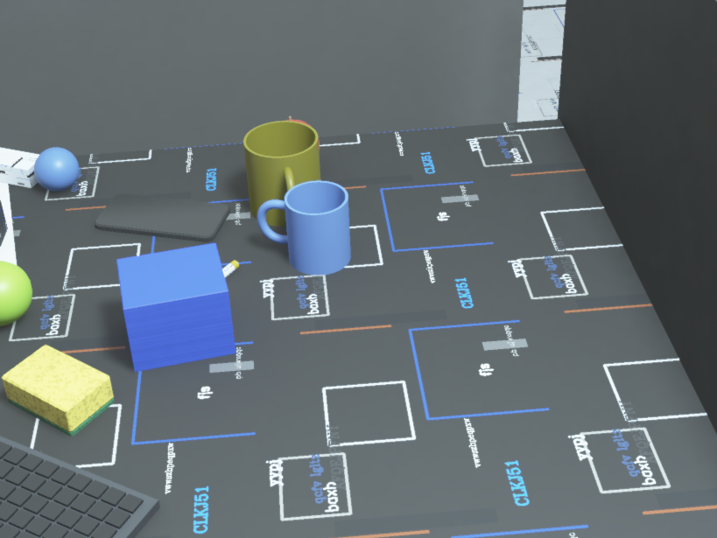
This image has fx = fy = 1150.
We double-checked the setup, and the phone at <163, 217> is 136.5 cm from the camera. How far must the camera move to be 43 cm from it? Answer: 93.5 cm
